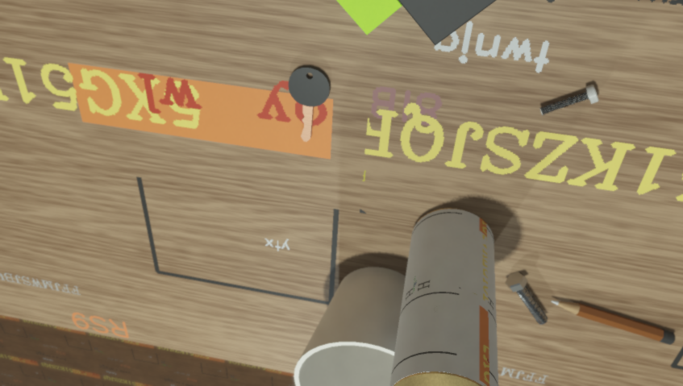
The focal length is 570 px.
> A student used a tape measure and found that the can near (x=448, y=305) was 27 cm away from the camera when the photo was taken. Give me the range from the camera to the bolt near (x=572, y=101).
approximately 27.8 cm
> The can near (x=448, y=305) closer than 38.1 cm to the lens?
yes
